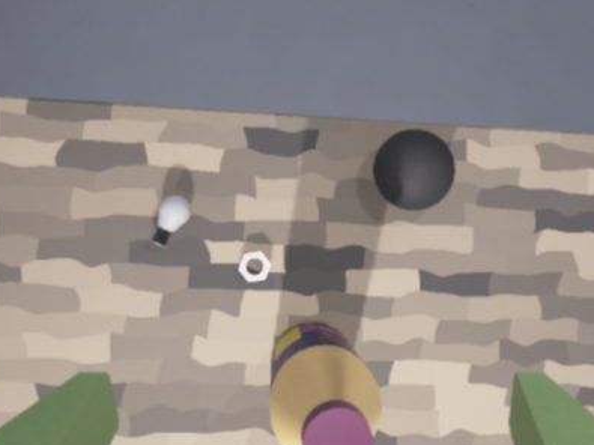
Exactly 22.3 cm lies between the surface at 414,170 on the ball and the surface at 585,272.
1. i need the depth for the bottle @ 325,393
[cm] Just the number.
35.3
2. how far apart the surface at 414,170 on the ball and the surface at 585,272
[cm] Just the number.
22.3
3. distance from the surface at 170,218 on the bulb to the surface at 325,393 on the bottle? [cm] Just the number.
23.7
